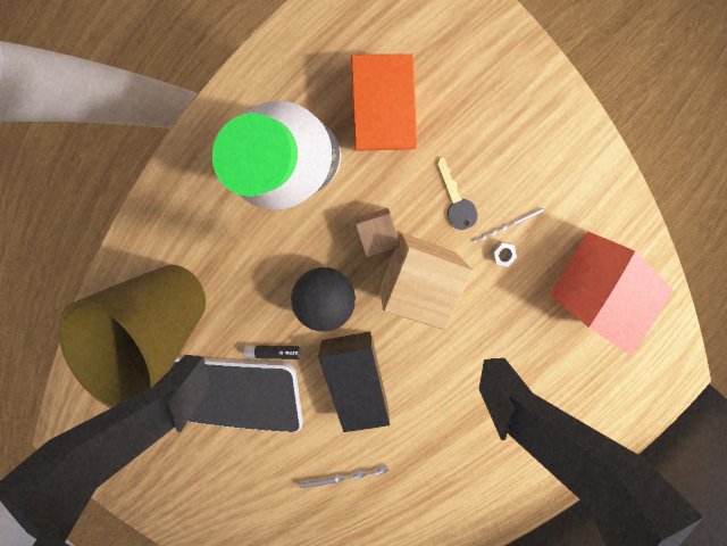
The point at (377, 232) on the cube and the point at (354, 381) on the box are 110 mm apart.
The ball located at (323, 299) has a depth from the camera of 210 mm.
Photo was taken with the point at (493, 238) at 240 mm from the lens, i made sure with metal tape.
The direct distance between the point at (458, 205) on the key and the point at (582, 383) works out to 219 mm.
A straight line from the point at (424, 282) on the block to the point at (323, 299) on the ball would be 61 mm long.
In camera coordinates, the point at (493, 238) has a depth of 240 mm.
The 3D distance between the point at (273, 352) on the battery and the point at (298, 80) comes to 197 mm.
